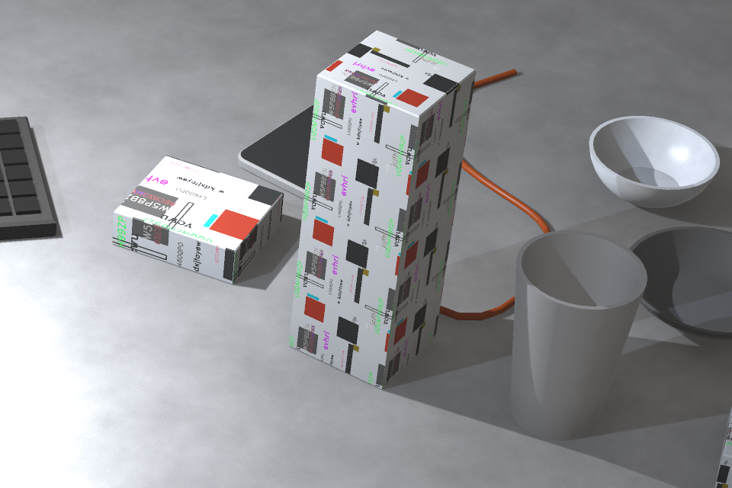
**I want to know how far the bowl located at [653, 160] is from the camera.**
The z-distance from the camera to the bowl located at [653, 160] is 1.68 meters.

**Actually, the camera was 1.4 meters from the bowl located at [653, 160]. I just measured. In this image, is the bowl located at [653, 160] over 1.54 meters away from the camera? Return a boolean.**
false

